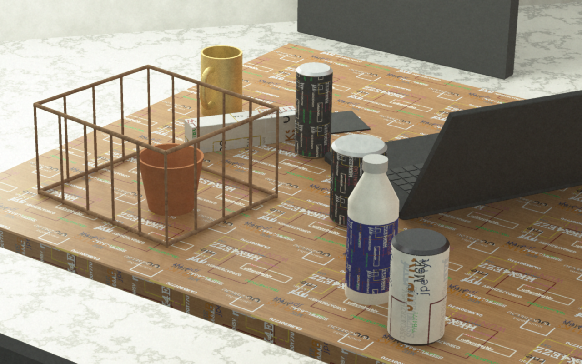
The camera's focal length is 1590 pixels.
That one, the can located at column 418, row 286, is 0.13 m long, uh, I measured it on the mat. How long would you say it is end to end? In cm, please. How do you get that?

Real size = 13.0 cm, as given
So the length is 13.0 cm.
